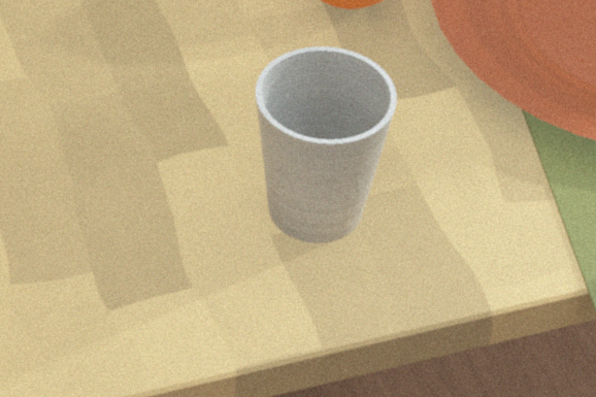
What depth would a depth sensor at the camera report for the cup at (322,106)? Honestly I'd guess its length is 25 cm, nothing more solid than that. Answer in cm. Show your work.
Real size ≈ 10.5 cm
Endpoints: (283, 231), (340, 48)
Size in pixels = √((340 − 283)² + (231 − 48)²) = 192 px
Focal length ≈ 2080 px
Depth = focal length × real size ÷ size in pixels = 2080 × 10.5 ÷ 192 = 113.8 cm
